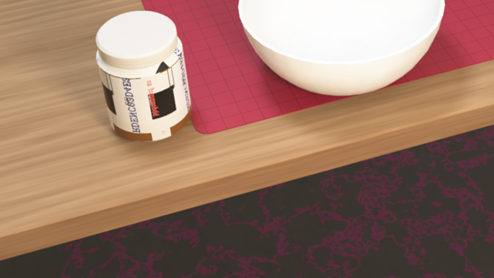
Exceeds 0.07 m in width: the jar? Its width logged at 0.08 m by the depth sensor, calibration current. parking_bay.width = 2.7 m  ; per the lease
Yep

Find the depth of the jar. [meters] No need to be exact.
0.96

